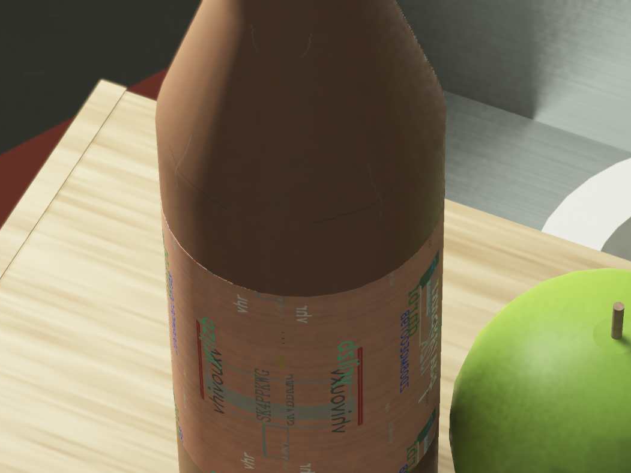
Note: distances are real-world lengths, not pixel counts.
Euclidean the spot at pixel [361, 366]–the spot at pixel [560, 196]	328 millimetres
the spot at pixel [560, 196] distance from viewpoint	1087 millimetres
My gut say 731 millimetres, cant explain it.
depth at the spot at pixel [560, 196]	1087 millimetres
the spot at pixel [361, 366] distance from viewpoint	768 millimetres
